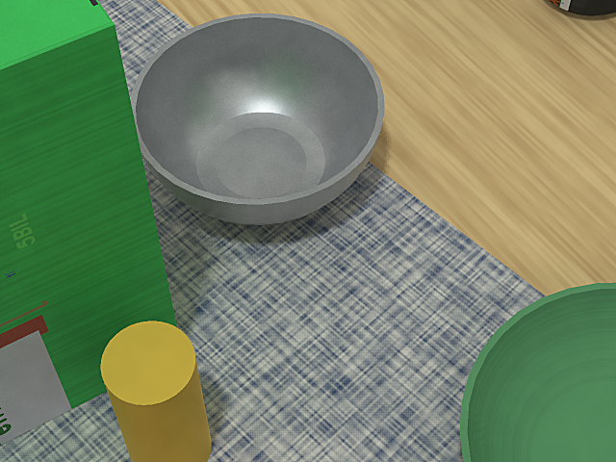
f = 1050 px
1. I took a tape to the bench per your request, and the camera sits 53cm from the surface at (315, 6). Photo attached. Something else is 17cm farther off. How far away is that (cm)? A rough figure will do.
Going by the figure you gave, it's 70cm.
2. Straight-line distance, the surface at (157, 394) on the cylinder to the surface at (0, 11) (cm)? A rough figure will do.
It comes to 13cm.
